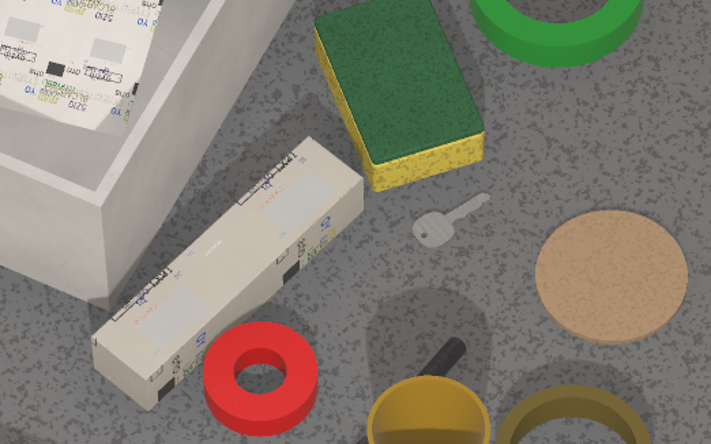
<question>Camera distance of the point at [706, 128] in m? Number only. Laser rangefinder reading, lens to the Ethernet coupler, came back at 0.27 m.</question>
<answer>3.74</answer>
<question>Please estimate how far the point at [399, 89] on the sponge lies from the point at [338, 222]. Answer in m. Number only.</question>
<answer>0.09</answer>
